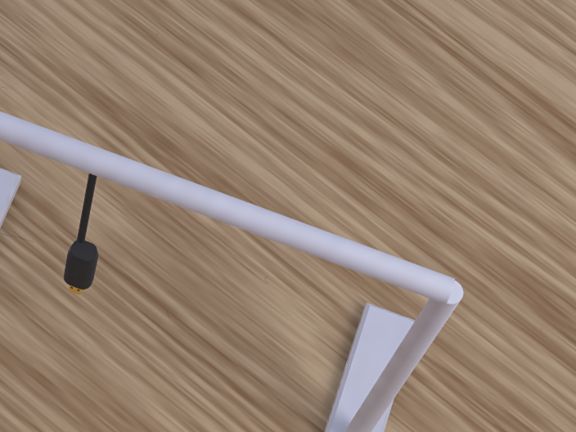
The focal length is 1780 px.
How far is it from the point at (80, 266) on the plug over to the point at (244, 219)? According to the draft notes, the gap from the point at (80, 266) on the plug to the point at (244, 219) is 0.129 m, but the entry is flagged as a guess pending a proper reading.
About 0.113 m

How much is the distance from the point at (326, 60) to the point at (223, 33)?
About 0.063 m

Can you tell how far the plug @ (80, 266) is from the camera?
About 0.848 m

